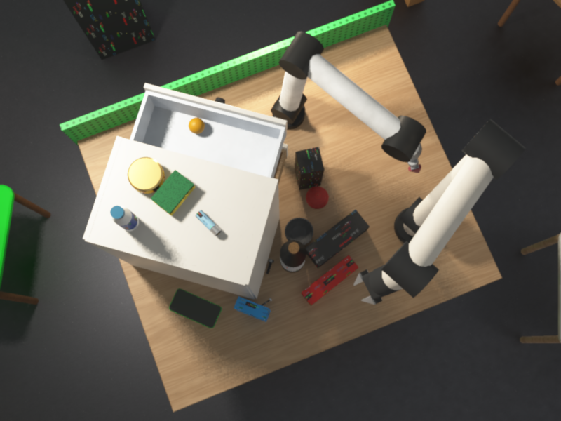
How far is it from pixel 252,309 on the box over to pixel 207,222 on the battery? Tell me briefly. Pixel 252,309 on the box and pixel 207,222 on the battery are 0.43 metres apart.
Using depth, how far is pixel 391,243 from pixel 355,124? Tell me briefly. Between pixel 391,243 and pixel 355,124, the distance is 0.4 metres.
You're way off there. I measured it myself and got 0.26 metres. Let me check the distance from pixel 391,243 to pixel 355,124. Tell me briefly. The vector from pixel 391,243 to pixel 355,124 has a length of 0.26 metres.
